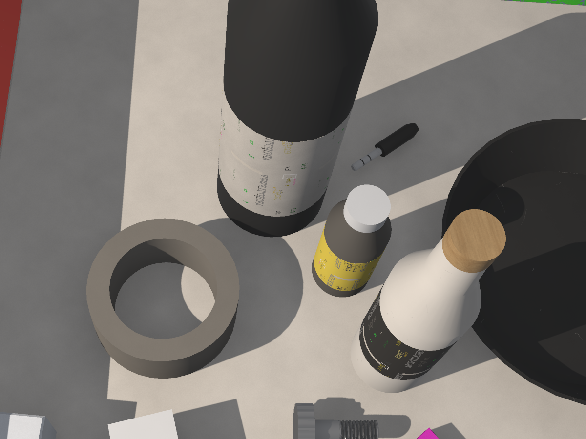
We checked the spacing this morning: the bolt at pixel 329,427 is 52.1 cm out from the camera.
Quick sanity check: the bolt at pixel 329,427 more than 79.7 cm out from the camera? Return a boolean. False
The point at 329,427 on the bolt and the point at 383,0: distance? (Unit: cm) 33.8 cm
